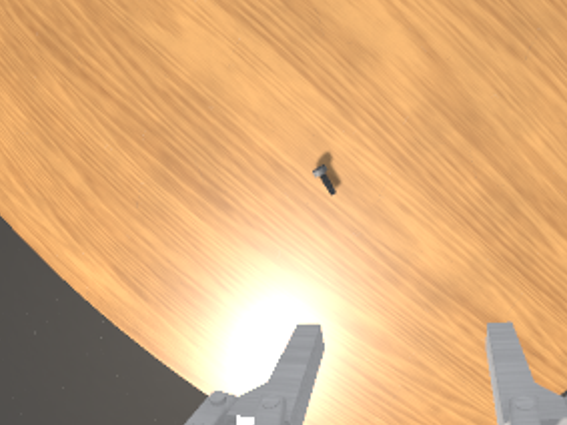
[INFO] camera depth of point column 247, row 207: 39 cm
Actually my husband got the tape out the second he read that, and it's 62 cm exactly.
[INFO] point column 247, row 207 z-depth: 62 cm
